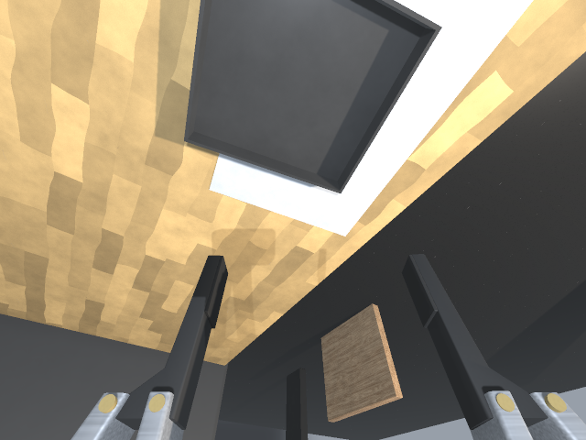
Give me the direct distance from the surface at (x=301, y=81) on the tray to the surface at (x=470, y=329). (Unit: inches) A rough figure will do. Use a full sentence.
Going straight from the surface at (x=301, y=81) on the tray to the surface at (x=470, y=329) covers 97 inches.
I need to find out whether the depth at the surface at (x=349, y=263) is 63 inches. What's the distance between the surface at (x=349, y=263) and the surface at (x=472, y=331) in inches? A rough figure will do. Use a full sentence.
Measured in 3D, the distance from the surface at (x=349, y=263) to the surface at (x=472, y=331) is 55 inches.
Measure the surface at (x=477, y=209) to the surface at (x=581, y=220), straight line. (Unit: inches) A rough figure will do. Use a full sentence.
Measured in 3D, the distance from the surface at (x=477, y=209) to the surface at (x=581, y=220) is 23 inches.
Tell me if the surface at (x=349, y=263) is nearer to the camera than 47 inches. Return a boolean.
False
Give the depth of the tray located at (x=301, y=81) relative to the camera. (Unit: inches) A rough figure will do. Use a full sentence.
The depth of the tray located at (x=301, y=81) is 14 inches.
